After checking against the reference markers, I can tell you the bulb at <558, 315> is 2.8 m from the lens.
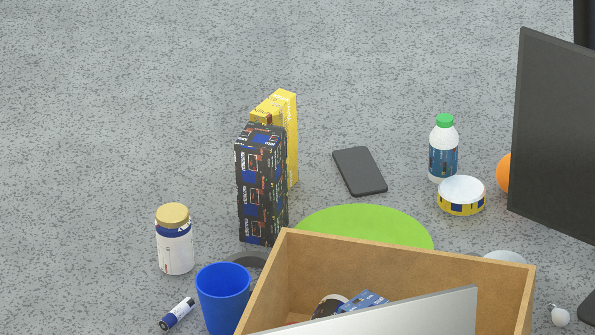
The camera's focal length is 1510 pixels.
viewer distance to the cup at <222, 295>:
2.85 m
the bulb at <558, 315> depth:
2.8 m
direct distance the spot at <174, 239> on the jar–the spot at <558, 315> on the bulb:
0.74 m
